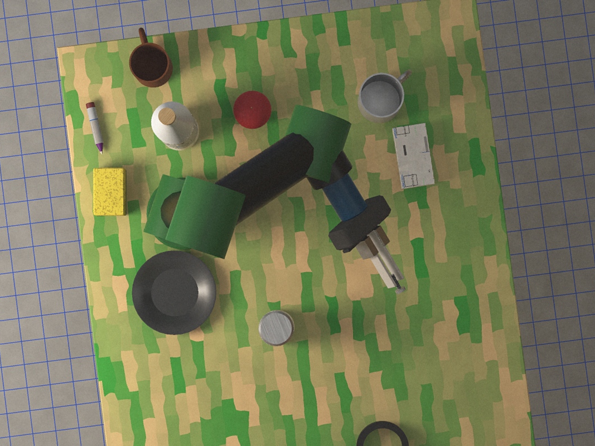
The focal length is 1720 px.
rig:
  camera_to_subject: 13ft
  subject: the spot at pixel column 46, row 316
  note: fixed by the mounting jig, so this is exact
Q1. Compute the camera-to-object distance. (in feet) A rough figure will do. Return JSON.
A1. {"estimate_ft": 13}

